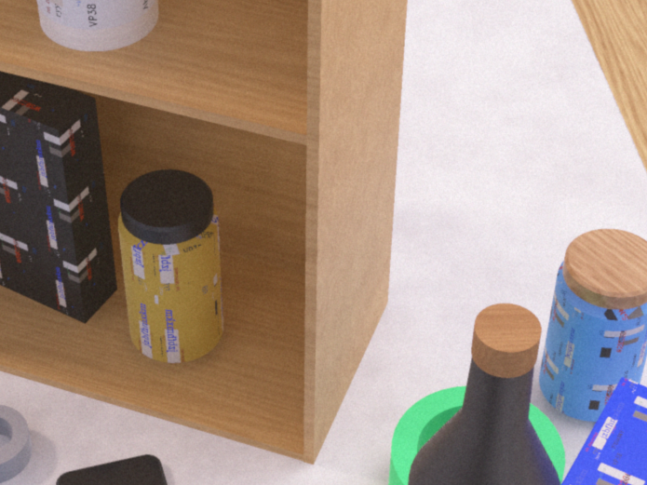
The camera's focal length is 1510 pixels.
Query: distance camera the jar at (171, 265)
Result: Roughly 97.4 cm
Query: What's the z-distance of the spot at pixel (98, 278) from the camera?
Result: Roughly 106.4 cm
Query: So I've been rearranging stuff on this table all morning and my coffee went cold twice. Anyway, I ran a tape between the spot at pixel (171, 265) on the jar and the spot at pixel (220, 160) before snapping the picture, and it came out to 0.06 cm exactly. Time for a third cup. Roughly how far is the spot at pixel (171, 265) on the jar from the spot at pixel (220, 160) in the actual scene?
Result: I think there's been a mix-up: it looks like 11.8 cm, not 0.06 cm.
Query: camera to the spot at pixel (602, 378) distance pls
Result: Roughly 98.6 cm
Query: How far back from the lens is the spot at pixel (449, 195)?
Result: Roughly 118.6 cm
